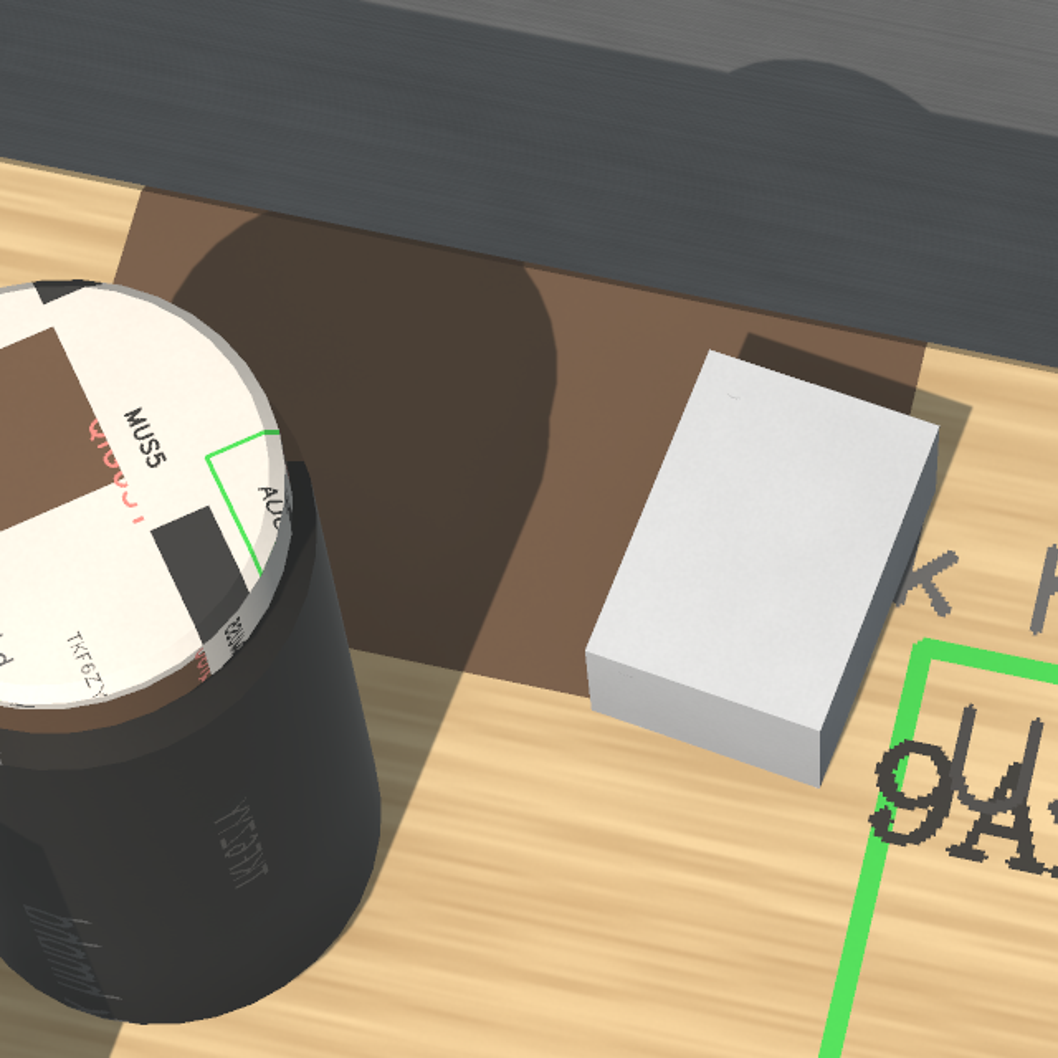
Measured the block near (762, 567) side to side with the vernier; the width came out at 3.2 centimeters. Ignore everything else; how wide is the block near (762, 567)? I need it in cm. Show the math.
True size ≈ 3.2 cm, as given
So the width is 3.2 cm.
